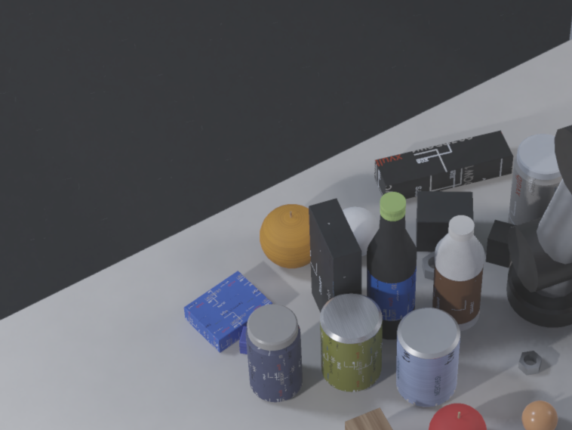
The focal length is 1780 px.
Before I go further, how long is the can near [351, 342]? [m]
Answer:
Roughly 0.12 m at its longest.
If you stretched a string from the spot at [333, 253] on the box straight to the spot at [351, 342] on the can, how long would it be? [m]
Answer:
That's roughly 0.11 m.
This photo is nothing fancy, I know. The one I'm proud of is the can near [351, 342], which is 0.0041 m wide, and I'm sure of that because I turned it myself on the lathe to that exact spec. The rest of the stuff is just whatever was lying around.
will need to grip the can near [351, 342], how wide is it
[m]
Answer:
About 0.07 m, going by the photo. Is 0.0041 m a typo?
